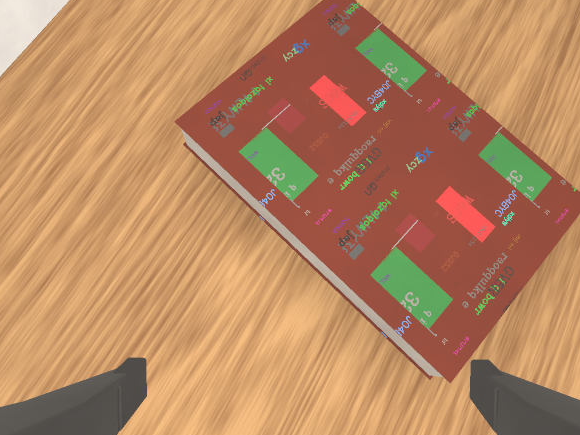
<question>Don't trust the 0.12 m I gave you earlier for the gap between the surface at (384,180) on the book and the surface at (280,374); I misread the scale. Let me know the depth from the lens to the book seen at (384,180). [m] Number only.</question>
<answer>0.263</answer>
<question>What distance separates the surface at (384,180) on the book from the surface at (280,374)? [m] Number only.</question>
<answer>0.122</answer>
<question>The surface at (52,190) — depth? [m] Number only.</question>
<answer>0.283</answer>
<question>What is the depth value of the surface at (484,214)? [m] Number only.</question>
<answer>0.262</answer>
